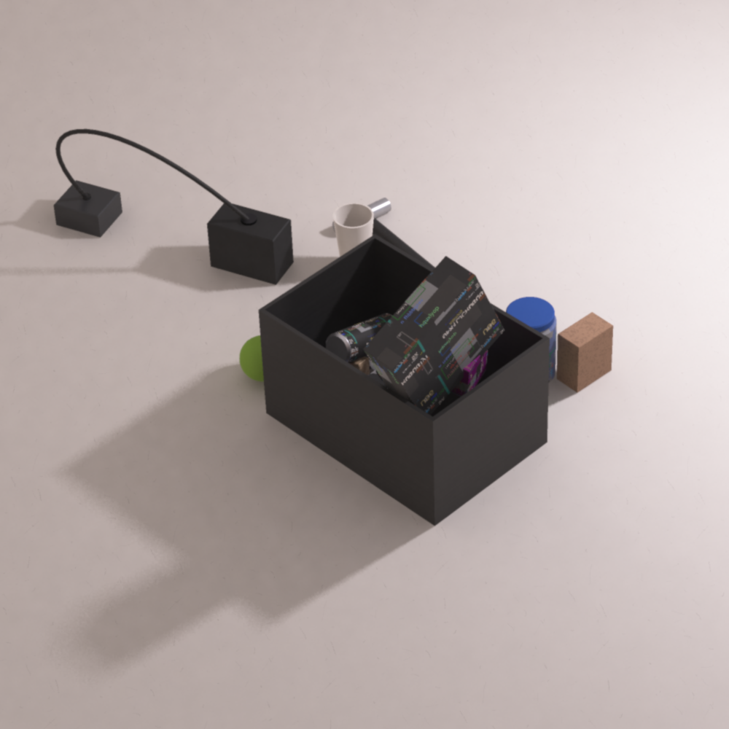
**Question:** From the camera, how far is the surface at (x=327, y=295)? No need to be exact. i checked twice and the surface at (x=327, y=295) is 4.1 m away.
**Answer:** 4.1 m

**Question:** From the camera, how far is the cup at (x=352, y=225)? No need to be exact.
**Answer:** 4.4 m

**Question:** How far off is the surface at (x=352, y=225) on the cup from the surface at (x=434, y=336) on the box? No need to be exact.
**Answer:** 0.6 m

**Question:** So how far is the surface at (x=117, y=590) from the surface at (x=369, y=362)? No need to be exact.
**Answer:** 0.5 m

